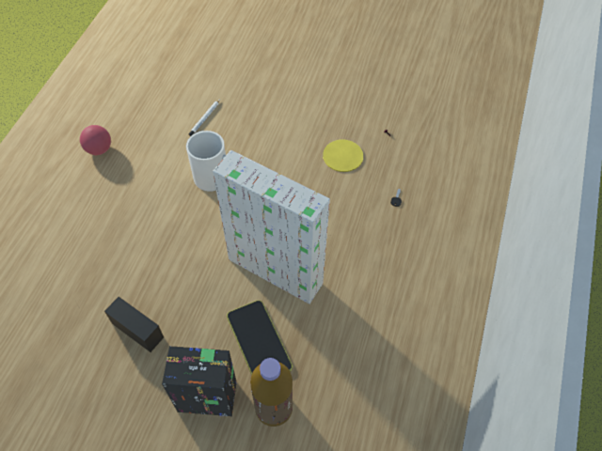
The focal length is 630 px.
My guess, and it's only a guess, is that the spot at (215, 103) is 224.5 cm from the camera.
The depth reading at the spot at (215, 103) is 148.3 cm.
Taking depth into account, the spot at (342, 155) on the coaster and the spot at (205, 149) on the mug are 30.4 cm apart.
